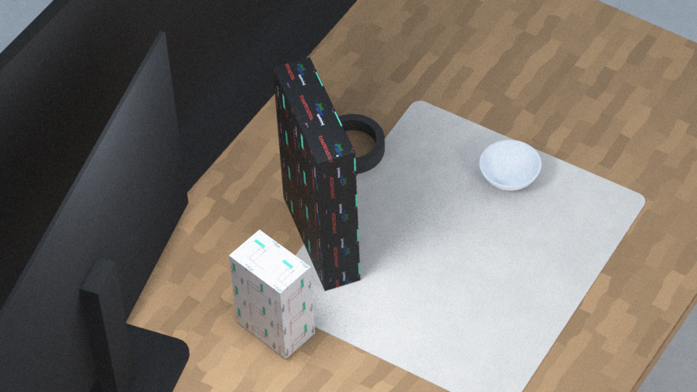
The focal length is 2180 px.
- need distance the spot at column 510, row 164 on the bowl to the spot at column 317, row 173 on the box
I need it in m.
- 0.45 m
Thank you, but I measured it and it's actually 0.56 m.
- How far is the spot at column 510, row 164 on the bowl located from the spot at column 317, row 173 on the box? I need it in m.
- 0.56 m
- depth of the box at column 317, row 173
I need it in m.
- 3.68 m
